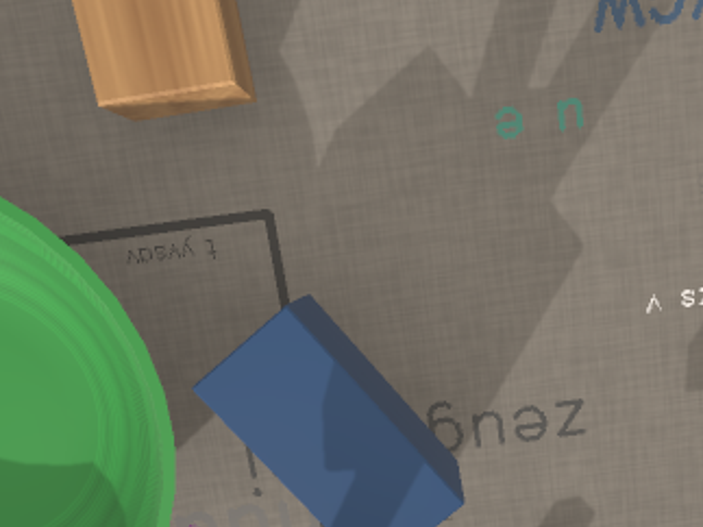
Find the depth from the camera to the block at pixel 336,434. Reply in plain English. Roughly 14.4 cm.
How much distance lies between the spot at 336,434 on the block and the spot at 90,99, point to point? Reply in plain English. The distance is about 11 cm.
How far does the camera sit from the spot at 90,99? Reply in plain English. About 18 cm.
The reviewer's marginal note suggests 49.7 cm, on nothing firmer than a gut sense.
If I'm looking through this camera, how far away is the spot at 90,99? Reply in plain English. Estimated at 18 cm.
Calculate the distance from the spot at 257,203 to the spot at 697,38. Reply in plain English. Around 12.7 cm.
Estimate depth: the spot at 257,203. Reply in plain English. About 17.6 cm.
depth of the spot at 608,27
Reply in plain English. Its depth is about 16.4 cm.
